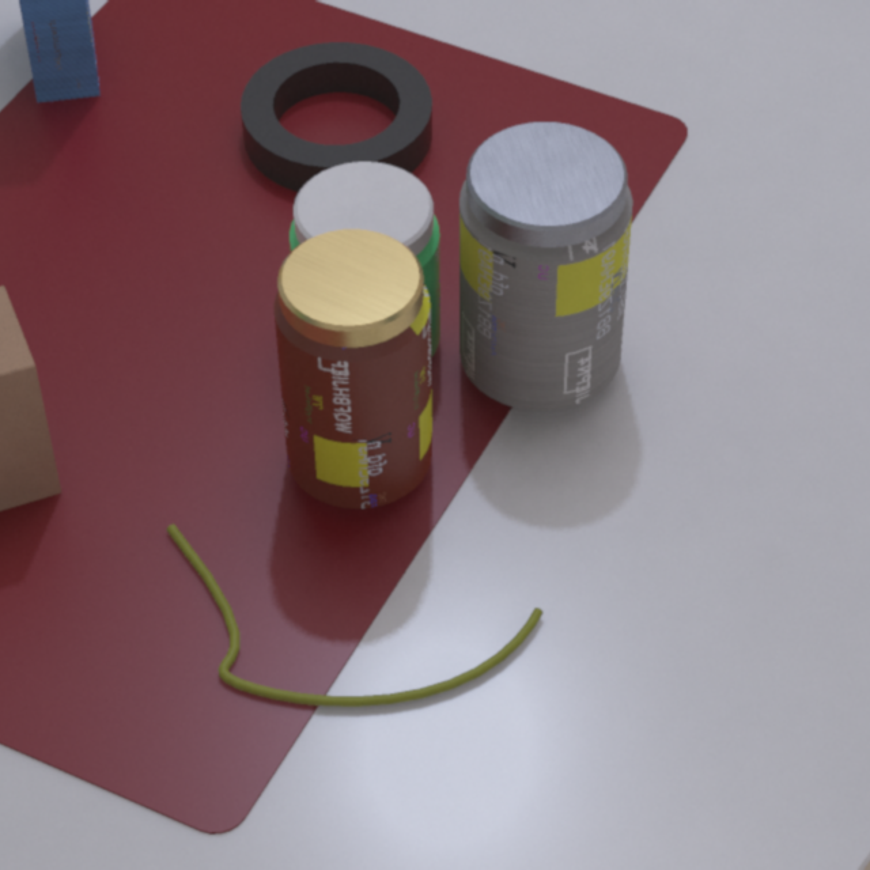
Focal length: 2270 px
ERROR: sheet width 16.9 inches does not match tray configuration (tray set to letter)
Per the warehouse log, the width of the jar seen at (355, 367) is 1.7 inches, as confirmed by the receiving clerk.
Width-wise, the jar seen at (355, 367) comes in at 1.7 inches.
